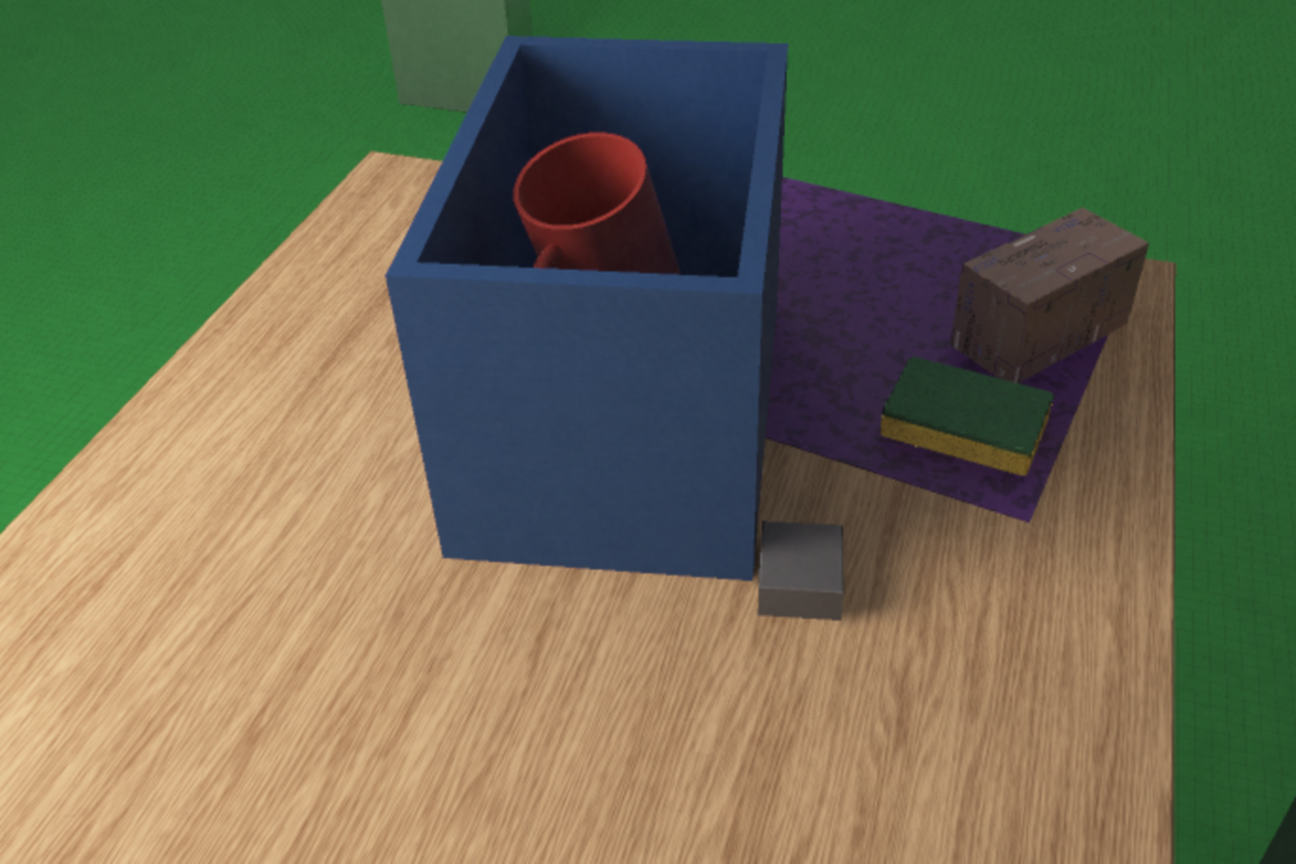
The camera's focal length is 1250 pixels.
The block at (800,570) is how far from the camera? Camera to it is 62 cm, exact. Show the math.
Depth ≈ 62.0 cm (your figure)
There's nothing to calculate: the depth is 62.0 cm.
